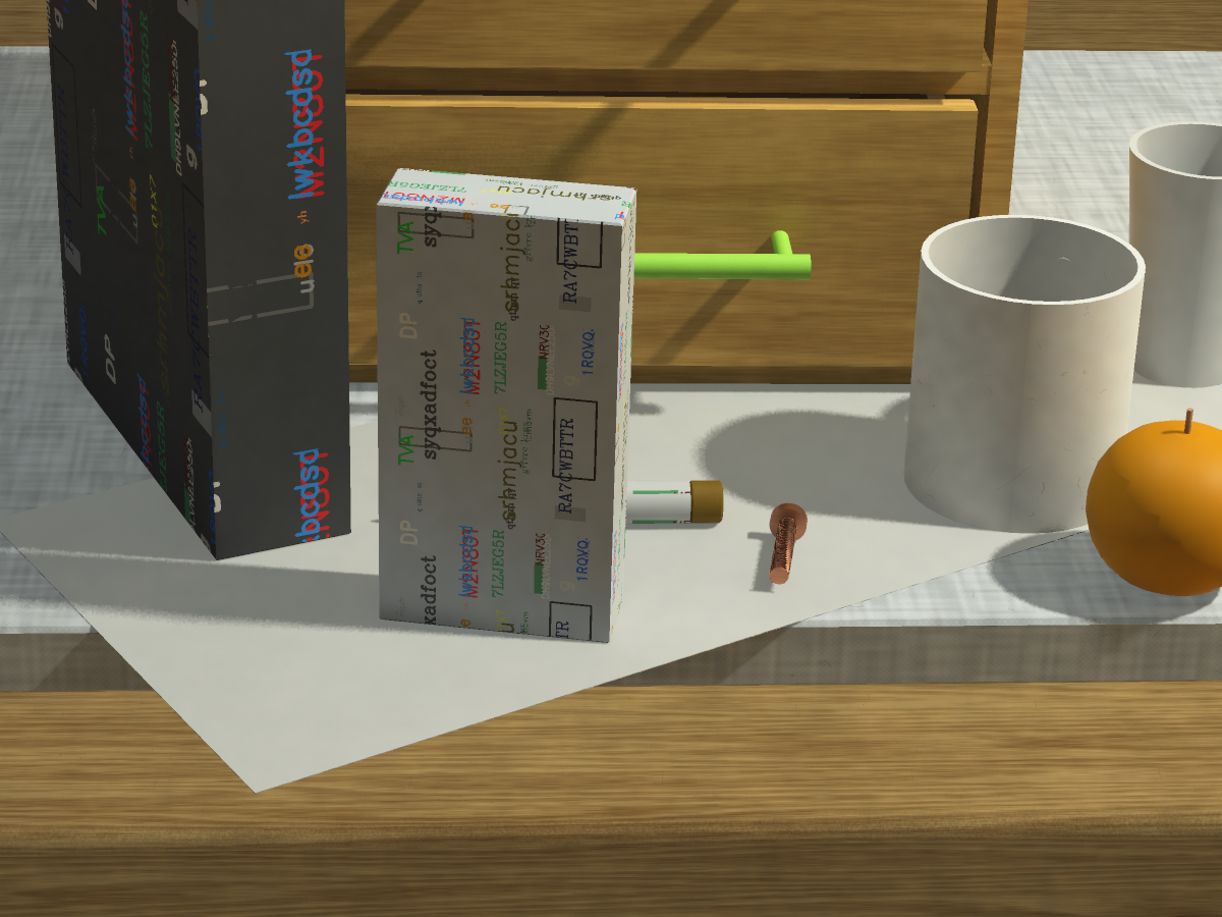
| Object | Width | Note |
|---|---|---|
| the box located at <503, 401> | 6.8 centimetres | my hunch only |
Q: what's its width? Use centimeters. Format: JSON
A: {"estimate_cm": 9.4}
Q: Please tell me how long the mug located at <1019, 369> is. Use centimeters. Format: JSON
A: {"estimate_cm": 13.7}
